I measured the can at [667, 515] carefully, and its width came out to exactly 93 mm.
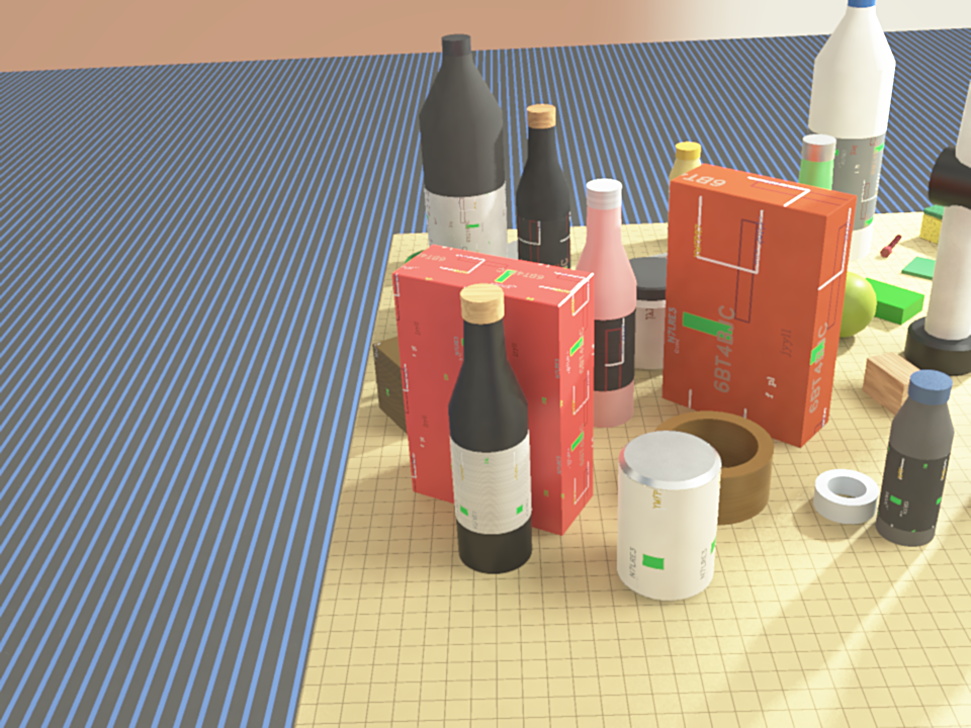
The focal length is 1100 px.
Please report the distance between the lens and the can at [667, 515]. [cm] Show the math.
Physical span = 9.3 cm (your figure)
Edge pixels: (618, 515), (716, 516)
Span in pixels = √((716 - 618)² + (516 - 515)²) = 98 px
Depth = focal length × physical span / span in pixels = 1100 × 9.3 / 98 = 104.4 cm
